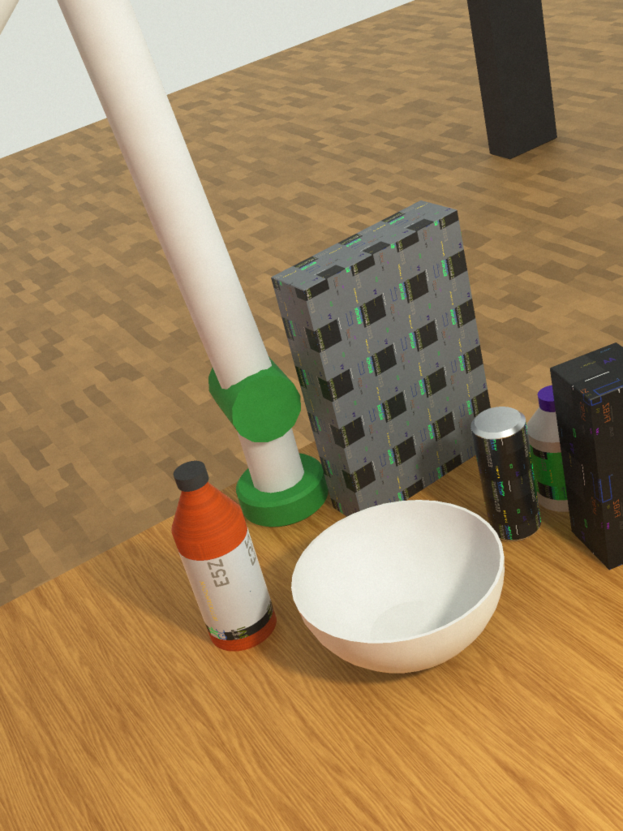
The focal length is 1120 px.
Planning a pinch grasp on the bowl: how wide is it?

19.2 cm

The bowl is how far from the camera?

110.3 cm

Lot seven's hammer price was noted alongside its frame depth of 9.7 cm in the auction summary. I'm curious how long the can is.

13.9 cm

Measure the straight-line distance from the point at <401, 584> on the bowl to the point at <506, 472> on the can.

15.1 cm

